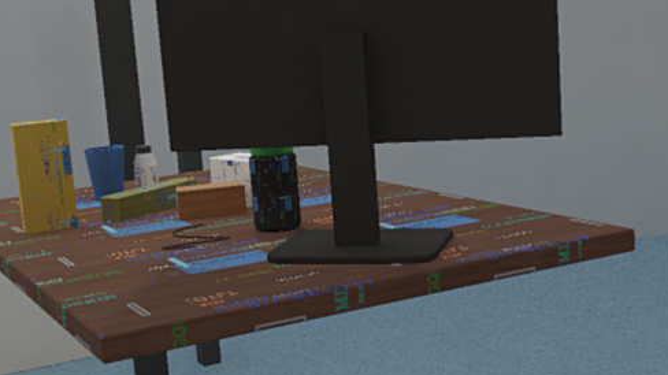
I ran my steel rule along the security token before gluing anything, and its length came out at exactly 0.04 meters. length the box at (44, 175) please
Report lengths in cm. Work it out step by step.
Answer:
Depth ≈ 169.1 cm
Edges: (38, 122), (51, 230)
Apparent span = √((51 - 38)² + (230 - 122)²) = 109 px
Focal length ≈ 1060 px
Actual span = depth · apparent span / focal length = 169.1 · 109 / 1060 = 17.4 cm
